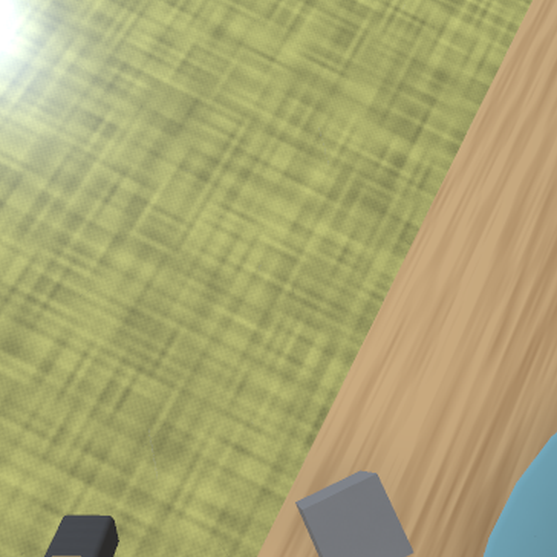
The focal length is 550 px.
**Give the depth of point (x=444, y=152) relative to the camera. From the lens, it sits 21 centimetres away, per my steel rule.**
21 centimetres.

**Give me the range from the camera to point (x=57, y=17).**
21.8 centimetres.

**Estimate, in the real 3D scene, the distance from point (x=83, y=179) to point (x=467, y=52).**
15.6 centimetres.

